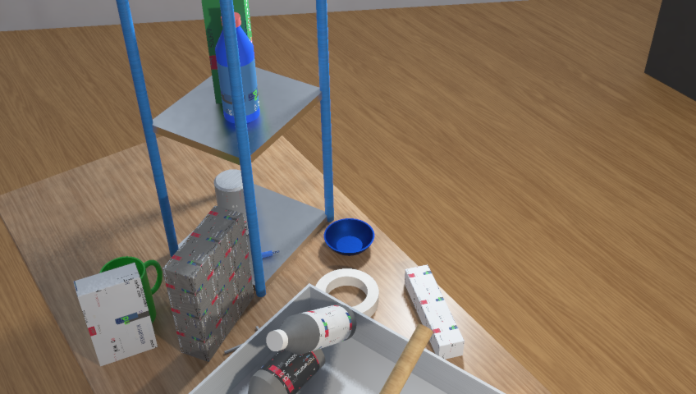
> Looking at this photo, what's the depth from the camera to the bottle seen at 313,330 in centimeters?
124
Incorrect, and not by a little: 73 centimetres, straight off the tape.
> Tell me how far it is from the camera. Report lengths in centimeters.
73
